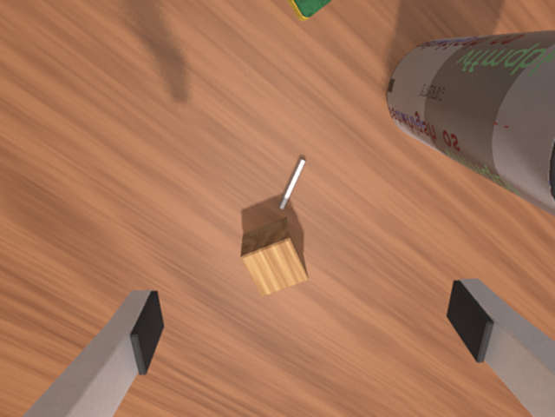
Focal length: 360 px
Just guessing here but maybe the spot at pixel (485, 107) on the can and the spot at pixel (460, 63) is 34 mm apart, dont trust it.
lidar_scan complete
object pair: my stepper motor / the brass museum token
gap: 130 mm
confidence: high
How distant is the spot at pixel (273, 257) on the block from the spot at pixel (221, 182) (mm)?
Roughly 56 mm
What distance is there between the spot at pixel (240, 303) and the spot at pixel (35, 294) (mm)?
Roughly 140 mm
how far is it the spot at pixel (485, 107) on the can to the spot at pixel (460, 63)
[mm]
Roughly 33 mm
